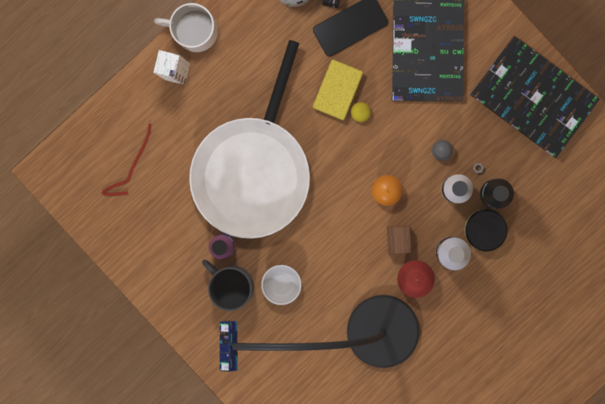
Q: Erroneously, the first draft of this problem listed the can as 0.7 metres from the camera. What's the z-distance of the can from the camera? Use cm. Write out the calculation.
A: True span ≈ 8.5 cm
Opposite edges: (464, 230), (507, 230)
Span in the image = 507 - 464 = 43 px
Focal length ≈ 1680 px
Depth = focal length * true span / span in the image = 1680 * 8.5 / 43 = 332.1 cm
